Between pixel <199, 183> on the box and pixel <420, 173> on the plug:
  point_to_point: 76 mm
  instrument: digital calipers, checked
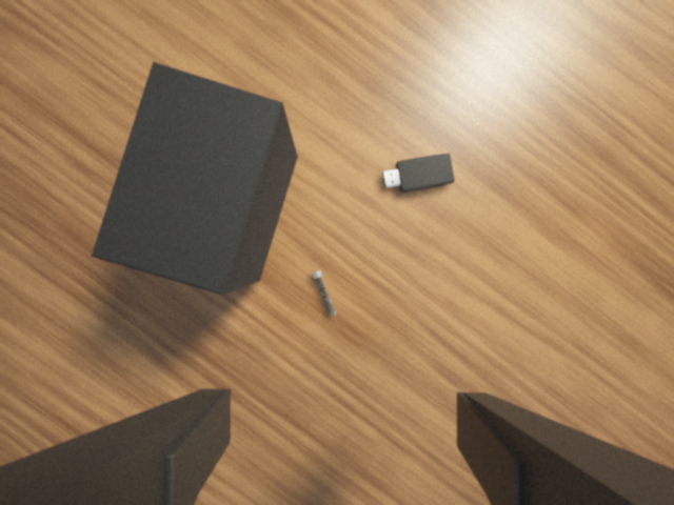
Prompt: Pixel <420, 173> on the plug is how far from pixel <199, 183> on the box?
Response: 76 mm

